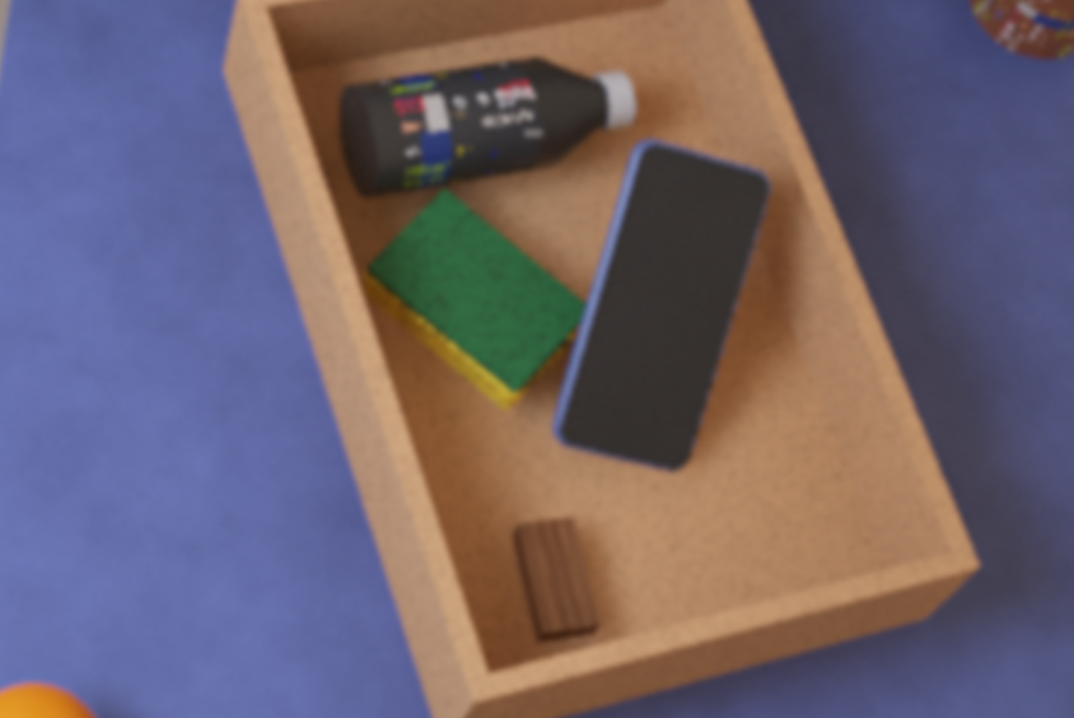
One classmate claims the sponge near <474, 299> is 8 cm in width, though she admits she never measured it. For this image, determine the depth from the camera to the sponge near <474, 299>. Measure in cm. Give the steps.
Real size ≈ 7.0 cm
Edge pixels: (431, 349), (515, 247)
Size in the image = √((515 - 431)² + (349 - 247)²) = 132 px
Focal length ≈ 2570 px
Distance from the camera = focal length · real size / size in the image = 2570 · 7.0 / 132 = 136.3 cm
